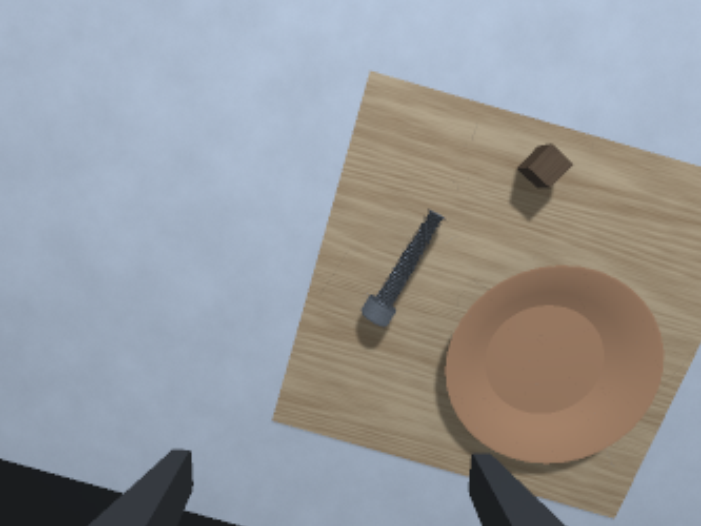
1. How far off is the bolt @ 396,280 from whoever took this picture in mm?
About 392 millimeters
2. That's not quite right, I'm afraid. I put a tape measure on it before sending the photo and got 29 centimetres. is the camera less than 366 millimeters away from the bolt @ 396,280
Yes
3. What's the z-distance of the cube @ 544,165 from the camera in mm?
About 270 millimeters
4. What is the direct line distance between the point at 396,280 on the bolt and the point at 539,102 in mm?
About 158 millimeters
